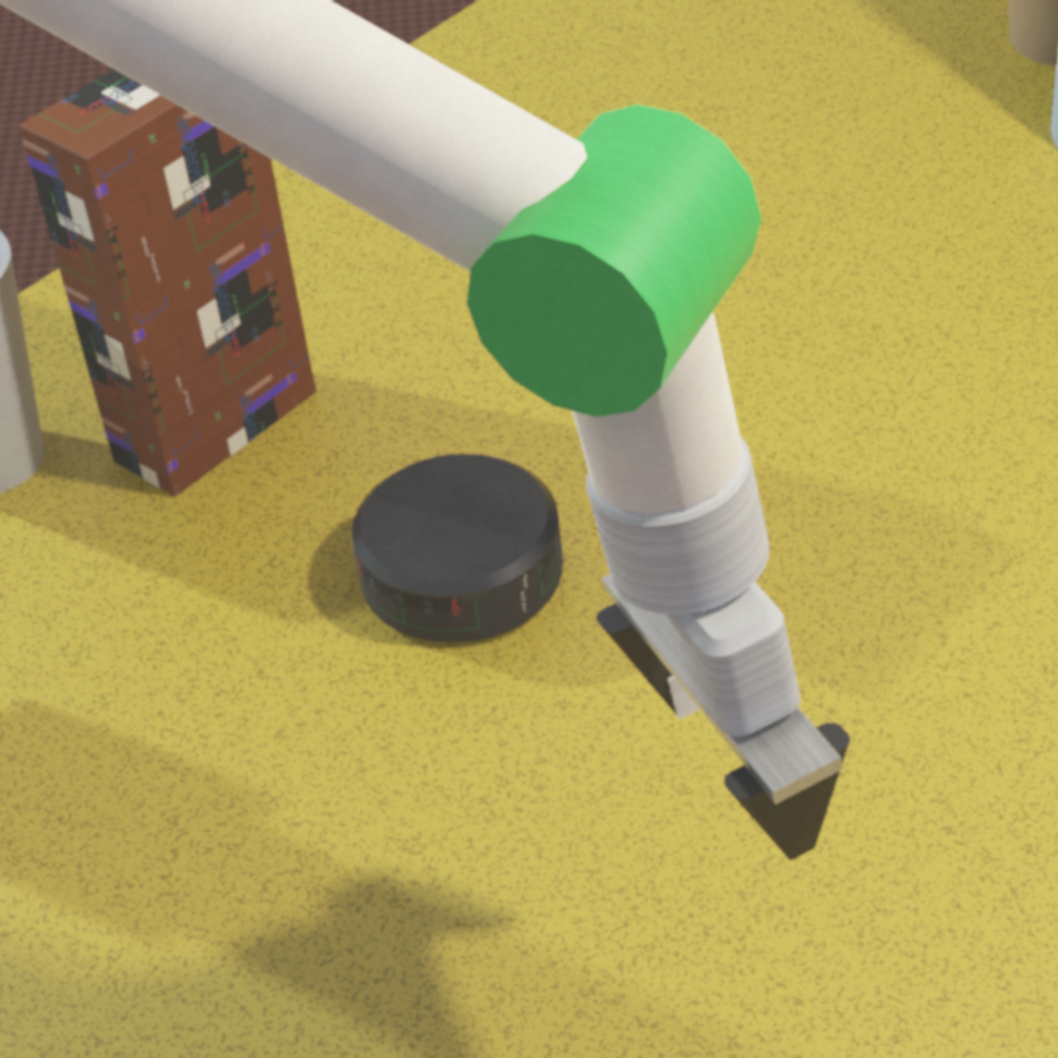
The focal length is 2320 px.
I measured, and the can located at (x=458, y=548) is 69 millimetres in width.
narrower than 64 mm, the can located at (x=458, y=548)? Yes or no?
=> no
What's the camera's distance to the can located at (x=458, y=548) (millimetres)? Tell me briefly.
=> 782 mm.
